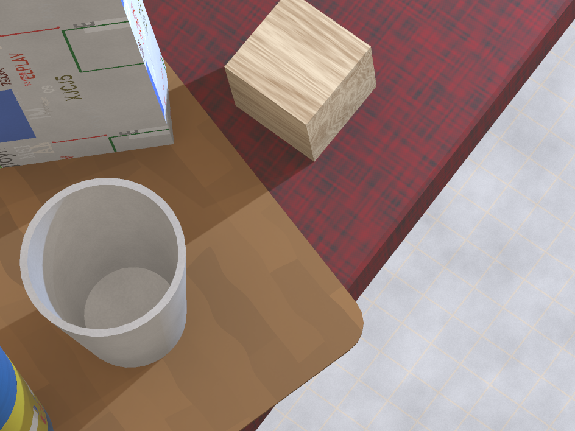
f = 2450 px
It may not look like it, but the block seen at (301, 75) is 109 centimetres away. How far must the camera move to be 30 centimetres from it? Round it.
79 centimetres

